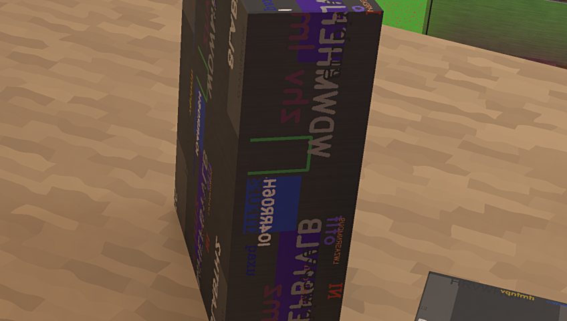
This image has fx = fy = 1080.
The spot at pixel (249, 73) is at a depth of 489 mm.
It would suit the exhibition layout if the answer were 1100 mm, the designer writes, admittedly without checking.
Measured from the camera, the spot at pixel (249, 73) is 489 mm away.
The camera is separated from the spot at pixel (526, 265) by 680 mm.
